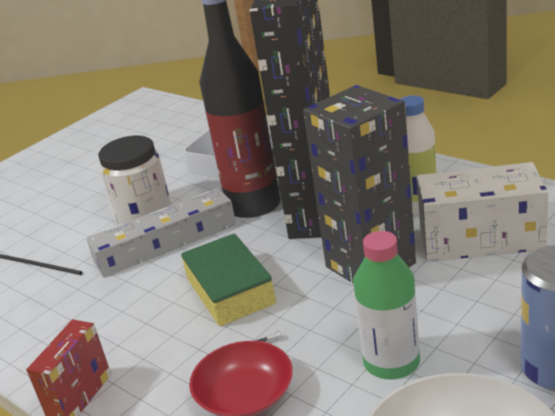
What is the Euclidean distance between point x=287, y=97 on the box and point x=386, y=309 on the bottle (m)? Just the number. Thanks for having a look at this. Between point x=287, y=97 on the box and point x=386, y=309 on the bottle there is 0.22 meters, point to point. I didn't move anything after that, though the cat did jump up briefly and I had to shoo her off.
0.22
